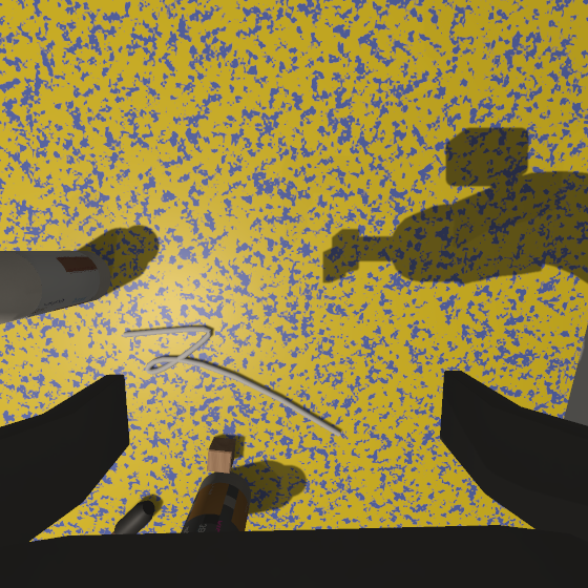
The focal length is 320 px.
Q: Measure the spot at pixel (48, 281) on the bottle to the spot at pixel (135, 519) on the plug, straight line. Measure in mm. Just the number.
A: 217
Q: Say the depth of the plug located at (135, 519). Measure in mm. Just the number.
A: 276
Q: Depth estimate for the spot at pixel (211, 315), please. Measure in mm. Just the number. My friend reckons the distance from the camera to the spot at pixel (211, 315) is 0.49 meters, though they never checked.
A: 270
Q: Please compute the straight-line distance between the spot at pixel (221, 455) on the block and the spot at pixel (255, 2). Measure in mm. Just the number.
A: 353
